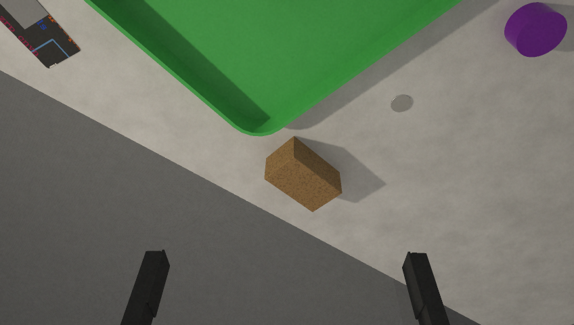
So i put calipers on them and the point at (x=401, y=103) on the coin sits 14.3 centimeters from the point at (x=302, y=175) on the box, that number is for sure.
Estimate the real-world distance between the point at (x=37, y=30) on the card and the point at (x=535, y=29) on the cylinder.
around 49.2 centimeters

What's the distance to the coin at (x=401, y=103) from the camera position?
around 43 centimeters

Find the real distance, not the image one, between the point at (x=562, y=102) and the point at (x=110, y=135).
around 128.7 centimeters

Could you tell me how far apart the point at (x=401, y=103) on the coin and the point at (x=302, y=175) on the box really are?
14.3 centimeters

